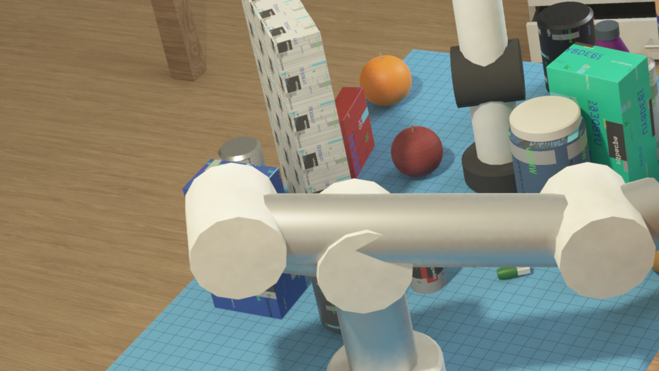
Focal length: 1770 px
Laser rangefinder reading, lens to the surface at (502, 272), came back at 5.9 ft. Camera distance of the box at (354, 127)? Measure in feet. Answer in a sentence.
Along the camera's viewing axis, the box at (354, 127) is 6.6 ft out.

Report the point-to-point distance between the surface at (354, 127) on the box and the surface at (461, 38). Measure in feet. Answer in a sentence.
The segment joining the surface at (354, 127) on the box and the surface at (461, 38) has a length of 0.7 ft.

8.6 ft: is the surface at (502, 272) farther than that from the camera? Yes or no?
no

